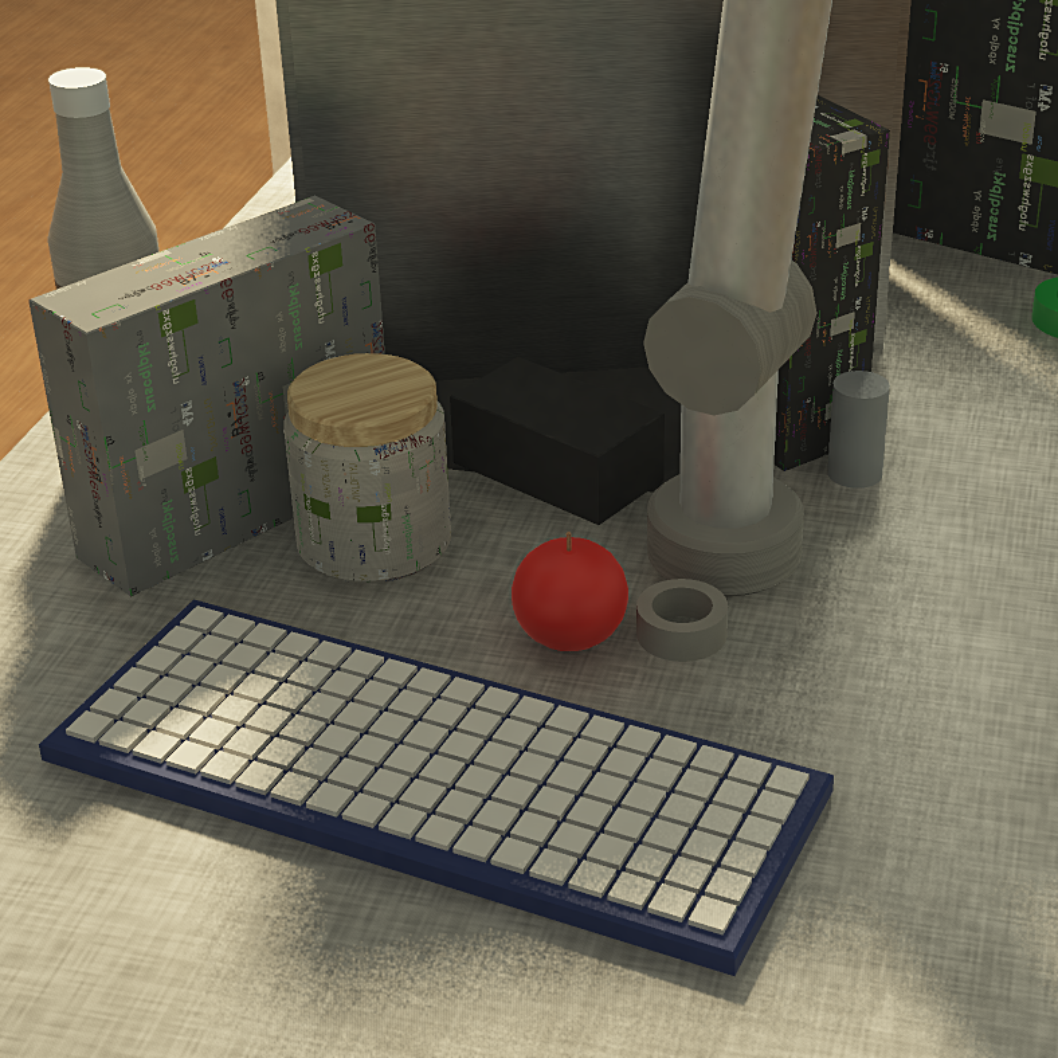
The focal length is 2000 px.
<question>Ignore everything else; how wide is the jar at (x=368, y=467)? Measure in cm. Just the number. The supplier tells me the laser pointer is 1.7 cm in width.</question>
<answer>8.4</answer>
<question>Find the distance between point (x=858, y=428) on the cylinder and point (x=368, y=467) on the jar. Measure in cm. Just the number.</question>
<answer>29.1</answer>
